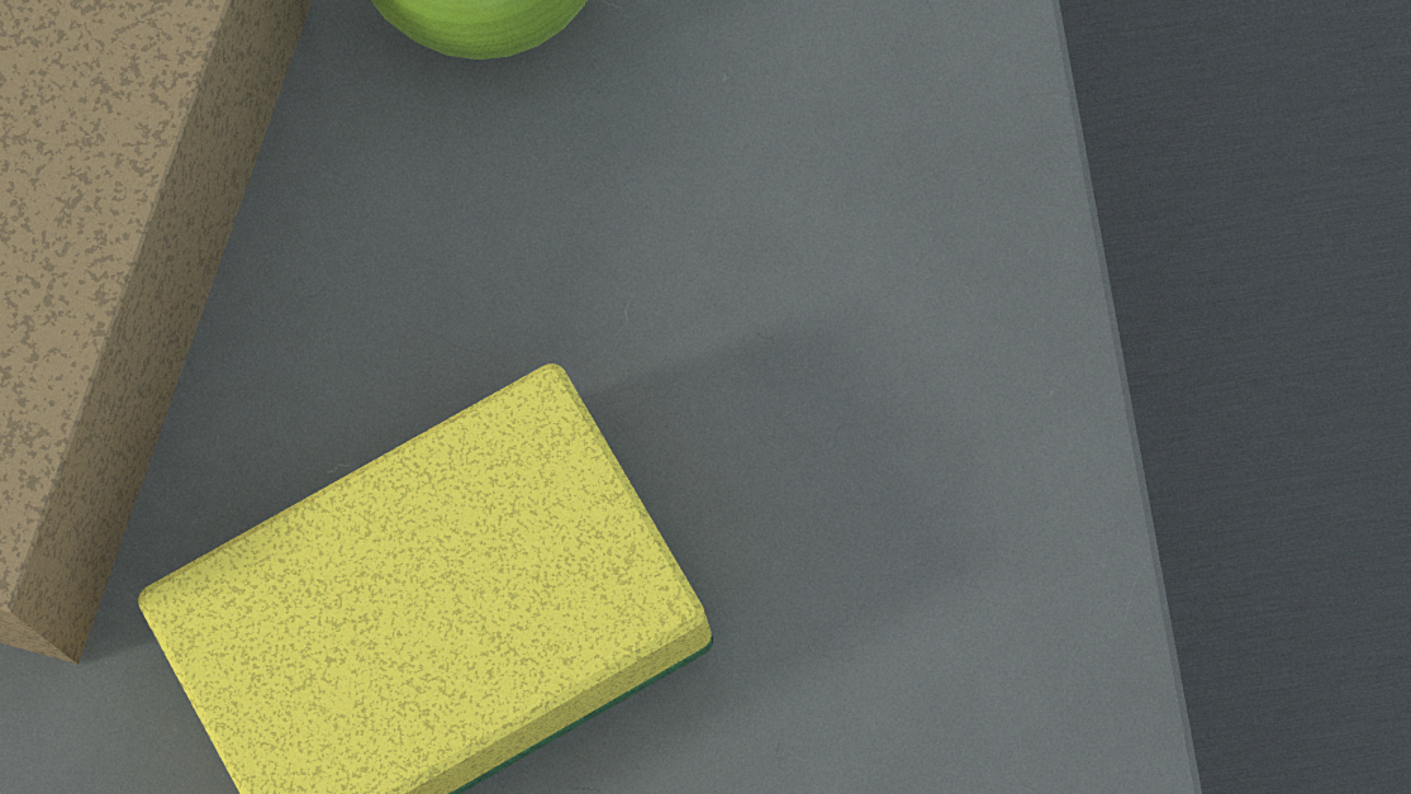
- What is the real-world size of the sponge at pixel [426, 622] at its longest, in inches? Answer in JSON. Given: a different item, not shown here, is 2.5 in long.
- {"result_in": 4.4}
